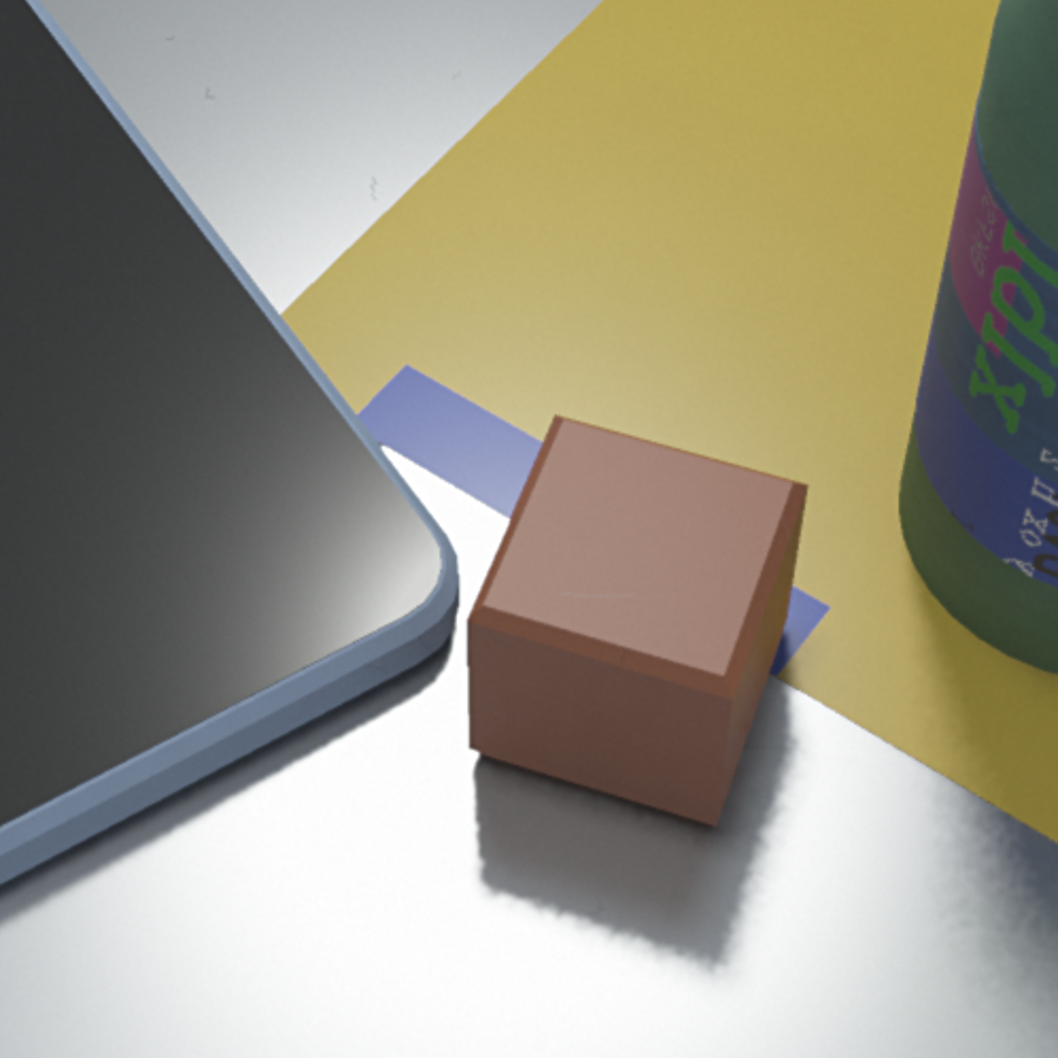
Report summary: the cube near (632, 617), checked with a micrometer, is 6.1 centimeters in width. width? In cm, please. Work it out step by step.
Actual size = 6.1 cm (as stated)
So the width is 6.1 cm.
